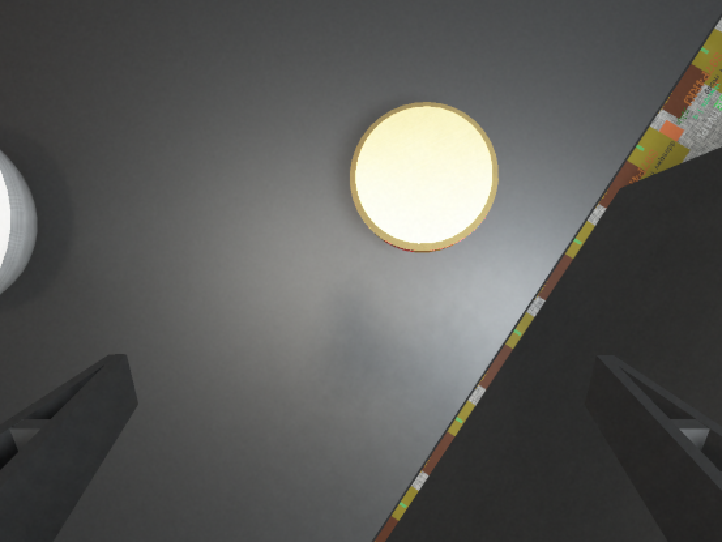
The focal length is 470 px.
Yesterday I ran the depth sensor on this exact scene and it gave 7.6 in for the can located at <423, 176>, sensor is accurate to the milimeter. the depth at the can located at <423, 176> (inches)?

The depth is 7.6 in.

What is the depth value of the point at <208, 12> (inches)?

That's 9.1 in.

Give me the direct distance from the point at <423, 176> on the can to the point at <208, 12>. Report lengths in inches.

It comes to 5.3 in.

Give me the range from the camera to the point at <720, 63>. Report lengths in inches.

That's 24.7 in.

